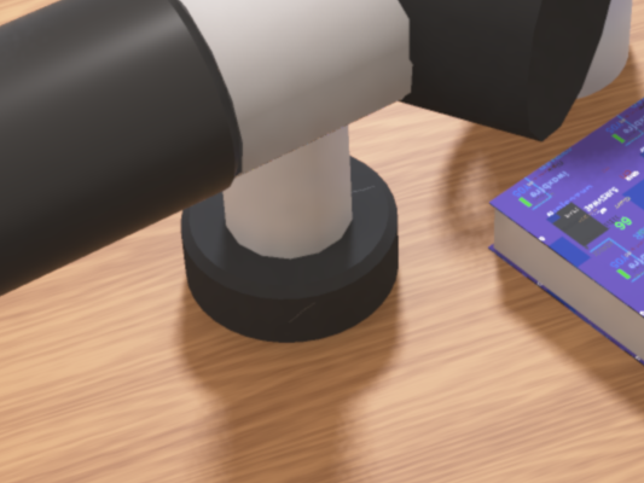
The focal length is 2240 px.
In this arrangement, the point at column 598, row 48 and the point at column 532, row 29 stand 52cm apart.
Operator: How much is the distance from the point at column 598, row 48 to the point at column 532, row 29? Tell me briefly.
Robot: 52cm
